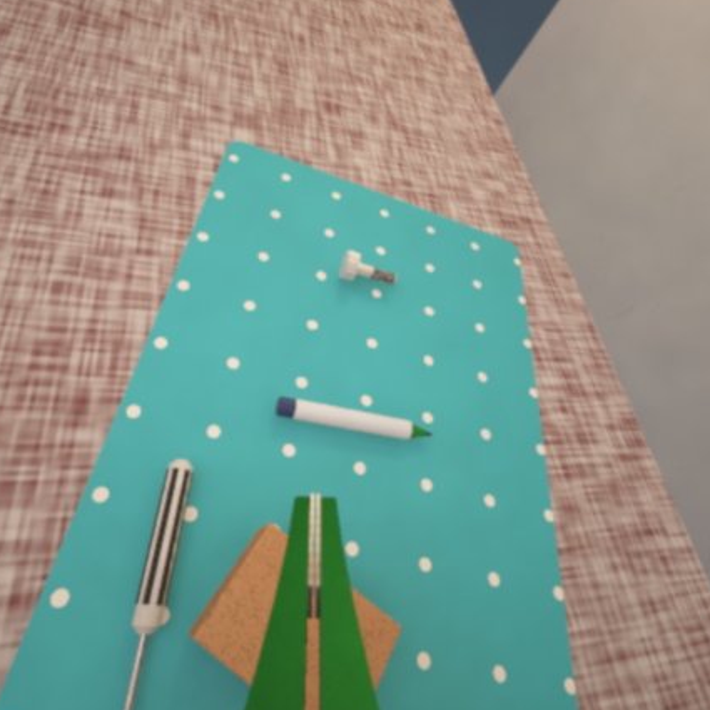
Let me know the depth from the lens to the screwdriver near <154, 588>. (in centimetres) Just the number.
17.8

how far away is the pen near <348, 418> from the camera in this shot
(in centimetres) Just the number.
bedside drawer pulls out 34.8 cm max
24.8

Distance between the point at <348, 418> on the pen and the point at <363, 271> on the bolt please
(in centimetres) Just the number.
10.6

